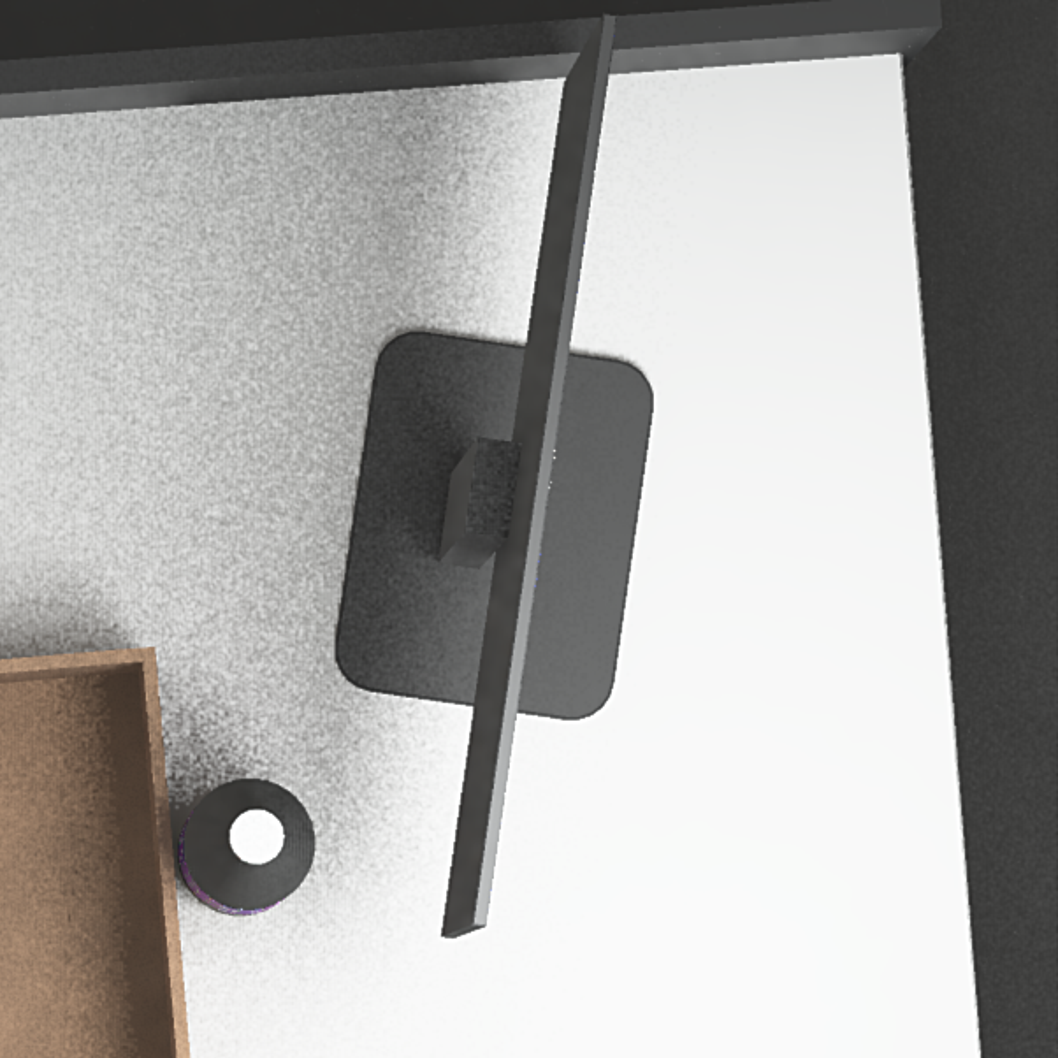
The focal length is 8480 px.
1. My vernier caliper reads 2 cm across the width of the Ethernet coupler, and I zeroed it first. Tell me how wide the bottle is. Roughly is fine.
8 cm
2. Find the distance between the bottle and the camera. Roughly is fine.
481 cm
